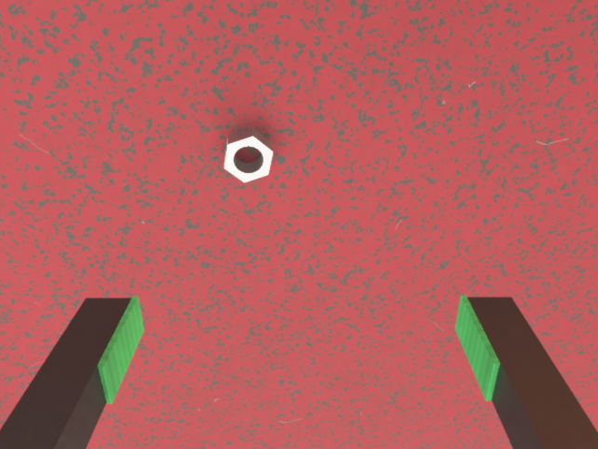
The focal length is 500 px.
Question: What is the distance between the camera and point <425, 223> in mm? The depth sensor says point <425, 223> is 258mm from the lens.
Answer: 258mm

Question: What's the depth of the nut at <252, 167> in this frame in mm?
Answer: About 224mm

